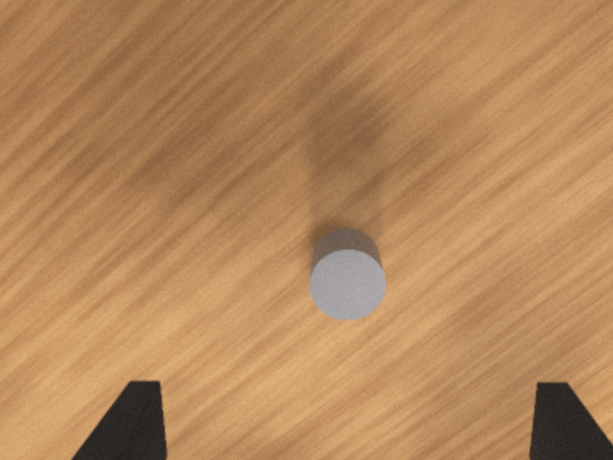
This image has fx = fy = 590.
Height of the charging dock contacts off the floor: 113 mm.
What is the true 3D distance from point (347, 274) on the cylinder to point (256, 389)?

roughly 87 mm

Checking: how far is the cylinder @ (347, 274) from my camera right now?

roughly 240 mm

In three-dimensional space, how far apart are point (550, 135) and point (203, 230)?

roughly 157 mm

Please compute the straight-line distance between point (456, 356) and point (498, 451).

roughly 59 mm

